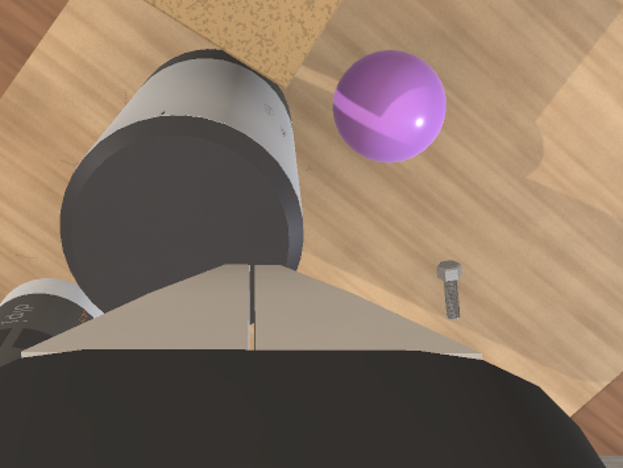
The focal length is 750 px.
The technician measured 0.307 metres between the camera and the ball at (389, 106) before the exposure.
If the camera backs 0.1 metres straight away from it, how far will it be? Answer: 0.407 metres
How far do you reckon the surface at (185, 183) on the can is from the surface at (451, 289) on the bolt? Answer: 0.204 metres
